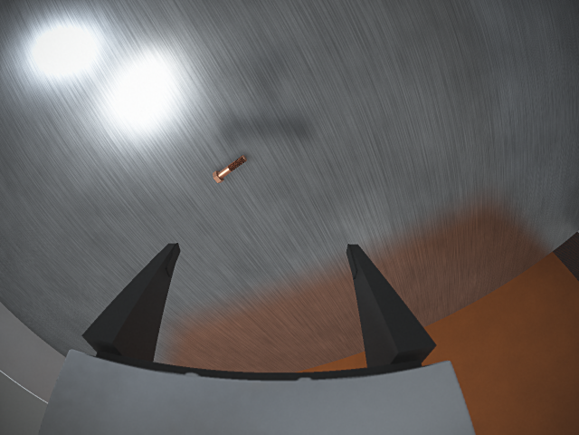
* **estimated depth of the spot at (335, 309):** 32.3 cm.
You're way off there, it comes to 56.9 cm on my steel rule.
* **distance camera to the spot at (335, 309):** 56.9 cm.
